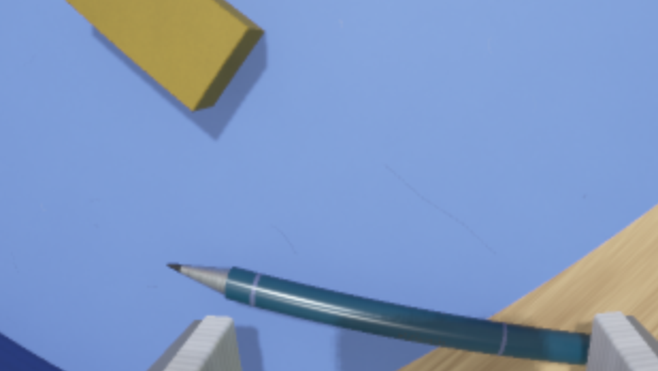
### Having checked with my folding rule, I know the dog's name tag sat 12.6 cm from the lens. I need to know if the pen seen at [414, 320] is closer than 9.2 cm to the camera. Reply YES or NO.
NO

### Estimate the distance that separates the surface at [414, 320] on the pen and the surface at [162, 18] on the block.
8.6 cm

